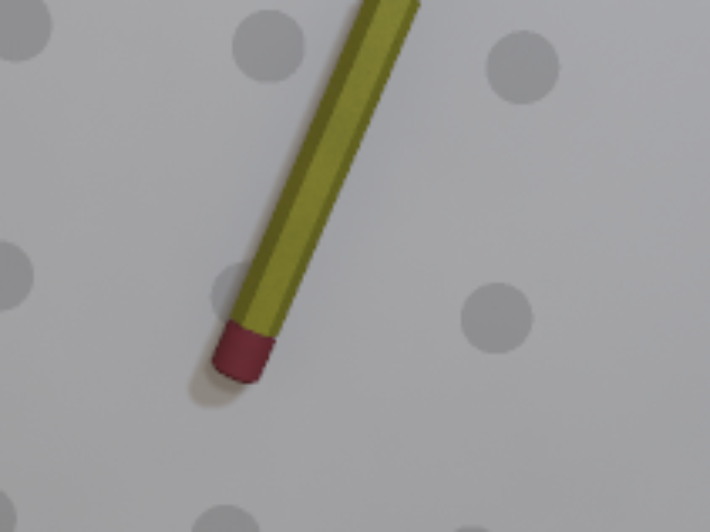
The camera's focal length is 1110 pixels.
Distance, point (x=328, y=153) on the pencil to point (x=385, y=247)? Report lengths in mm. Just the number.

24

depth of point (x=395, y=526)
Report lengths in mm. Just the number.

228

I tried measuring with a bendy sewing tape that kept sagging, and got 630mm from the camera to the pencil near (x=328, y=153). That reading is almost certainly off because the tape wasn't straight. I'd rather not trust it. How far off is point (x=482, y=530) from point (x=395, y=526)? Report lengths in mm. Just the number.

17

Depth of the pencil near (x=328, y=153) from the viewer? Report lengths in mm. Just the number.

204

